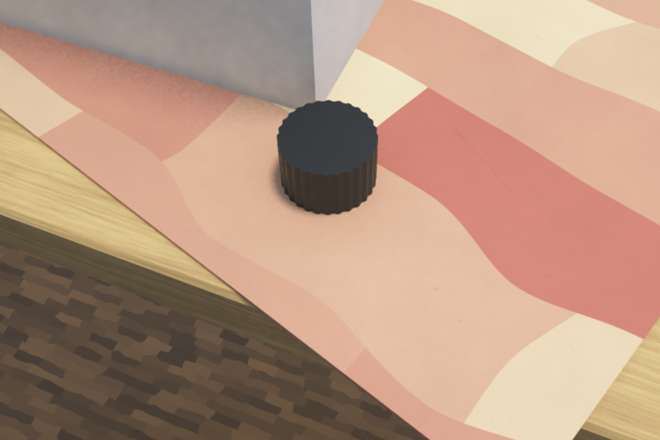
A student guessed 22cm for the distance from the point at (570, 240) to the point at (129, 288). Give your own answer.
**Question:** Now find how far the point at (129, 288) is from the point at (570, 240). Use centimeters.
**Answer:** 16.4cm

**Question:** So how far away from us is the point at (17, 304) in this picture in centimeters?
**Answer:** 123cm

